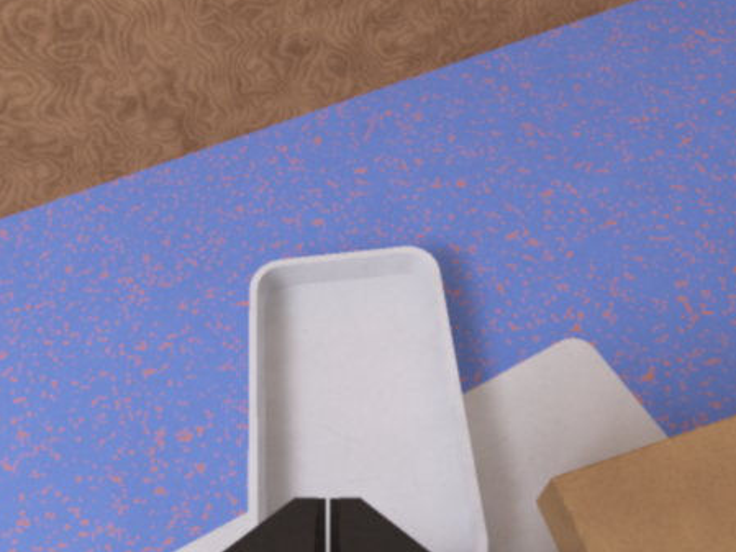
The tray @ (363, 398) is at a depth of 28.9 centimetres.
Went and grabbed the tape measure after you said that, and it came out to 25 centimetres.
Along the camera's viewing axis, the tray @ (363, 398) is 25 centimetres out.
